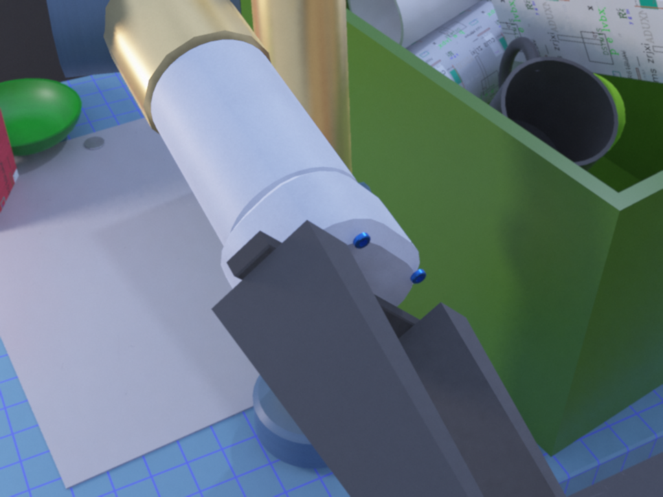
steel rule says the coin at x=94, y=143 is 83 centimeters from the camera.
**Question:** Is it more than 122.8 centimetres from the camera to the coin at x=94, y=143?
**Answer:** no

